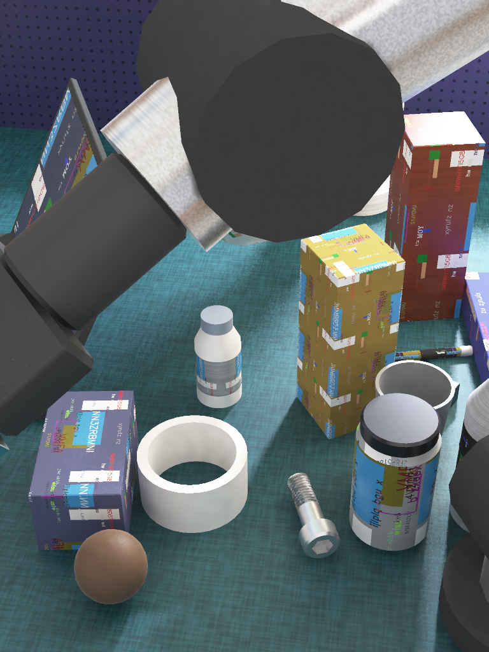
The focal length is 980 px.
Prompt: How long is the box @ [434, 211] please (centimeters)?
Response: 22 centimetres

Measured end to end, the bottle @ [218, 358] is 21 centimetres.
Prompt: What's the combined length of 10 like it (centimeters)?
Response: 210 centimetres

